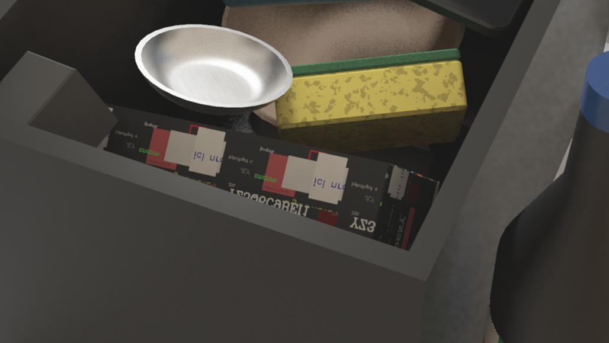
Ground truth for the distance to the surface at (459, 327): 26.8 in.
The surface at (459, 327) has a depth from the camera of 26.8 in.
